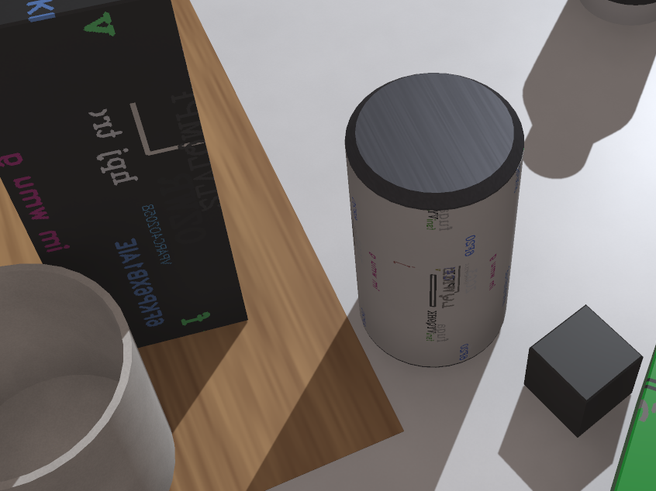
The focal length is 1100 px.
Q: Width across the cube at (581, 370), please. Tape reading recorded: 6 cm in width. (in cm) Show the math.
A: Actual span ≈ 6.0 cm, as given
Answer: 6.0 cm
